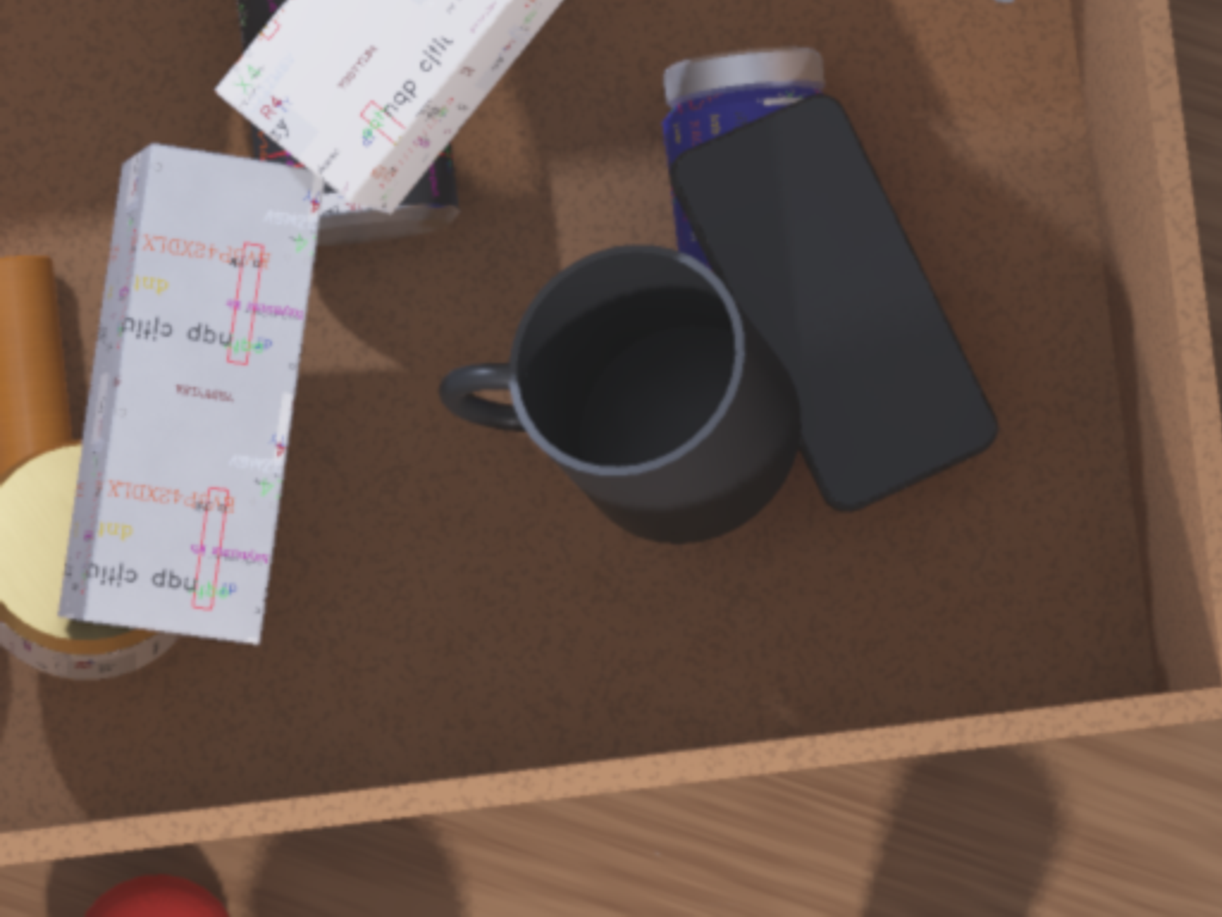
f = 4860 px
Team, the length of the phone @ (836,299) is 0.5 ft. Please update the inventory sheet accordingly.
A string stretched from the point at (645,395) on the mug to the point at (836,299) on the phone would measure 0.3 ft.
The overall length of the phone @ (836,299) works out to 0.5 ft.
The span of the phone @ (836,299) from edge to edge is 0.2 ft.
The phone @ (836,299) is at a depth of 6.1 ft.
